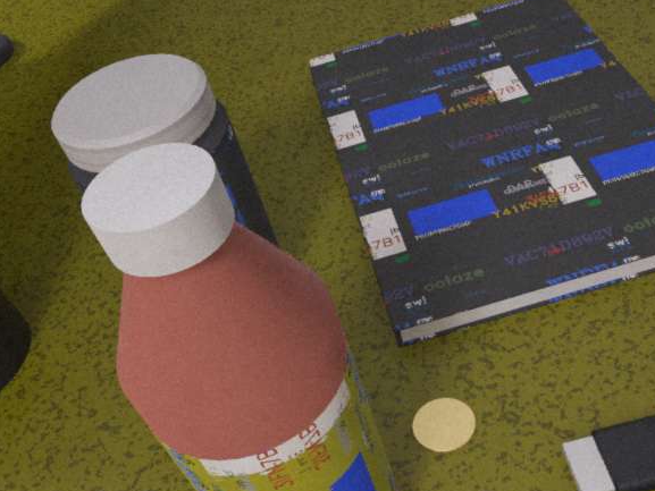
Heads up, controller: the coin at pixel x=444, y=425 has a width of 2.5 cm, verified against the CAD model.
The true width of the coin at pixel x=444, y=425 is 2.5 cm.
